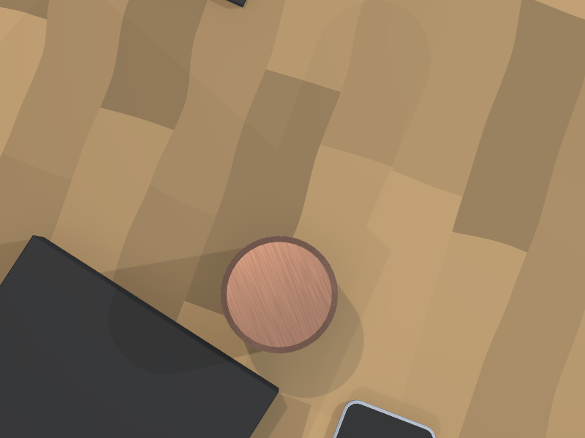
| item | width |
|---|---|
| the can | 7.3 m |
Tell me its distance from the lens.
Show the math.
7.3 m can't be right, so I'll go by the picture.
True size ≈ 7.3 cm
Endpoints: (221, 294), (337, 294)
Apparent size = 337 - 221 = 116 px
Focal length ≈ 1230 px
Depth = focal length · true size / apparent size = 1230 · 7.3 / 116 = 77.4 cm
